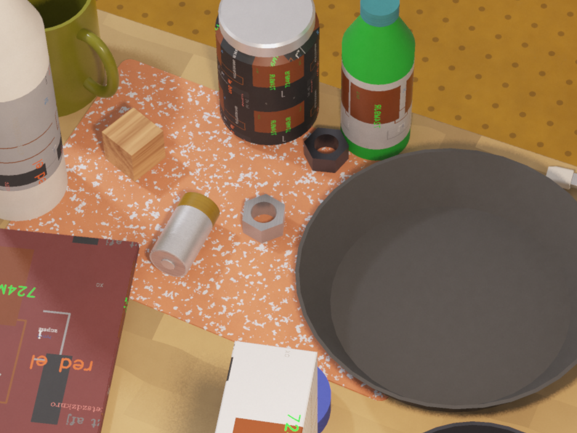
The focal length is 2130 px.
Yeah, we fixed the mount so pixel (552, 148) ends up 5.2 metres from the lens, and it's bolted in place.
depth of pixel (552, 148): 5.2 metres
